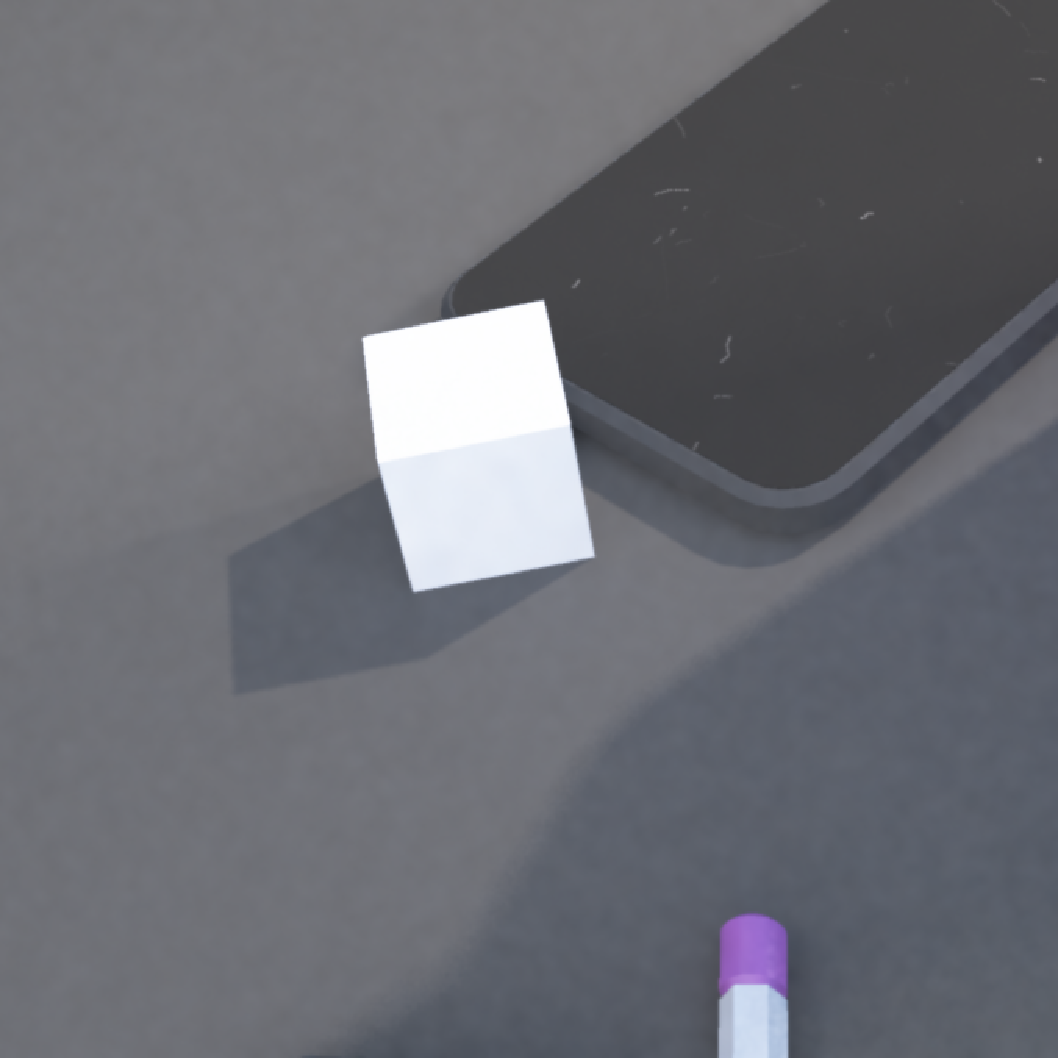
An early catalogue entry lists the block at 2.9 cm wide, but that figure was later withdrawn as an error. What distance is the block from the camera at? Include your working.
Real size: about 2.5 cm
Edge pixels: (380, 466), (569, 428)
Apparent size = sqrt((569 - 380)^2 + (466 - 428)^2) = 193 px
Focal length: about 2190 px
Depth = focal length * real size / apparent size = 2190 * 2.5 / 193 = 28.4 cm
